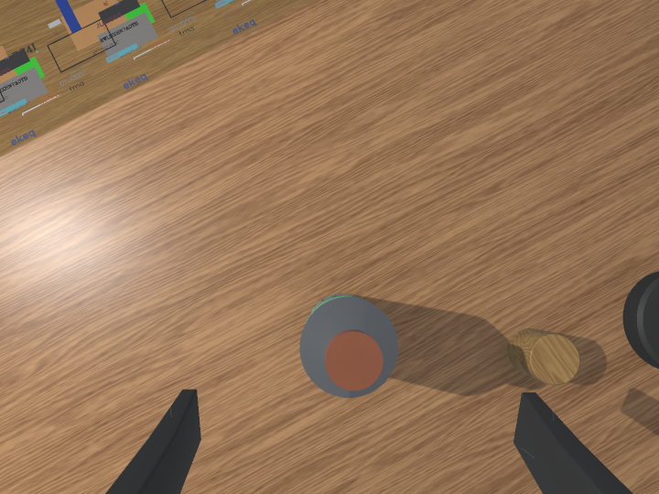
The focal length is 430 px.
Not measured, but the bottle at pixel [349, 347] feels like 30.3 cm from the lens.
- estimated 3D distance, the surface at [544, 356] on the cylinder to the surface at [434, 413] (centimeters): 10.3
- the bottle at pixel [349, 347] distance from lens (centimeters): 22.3
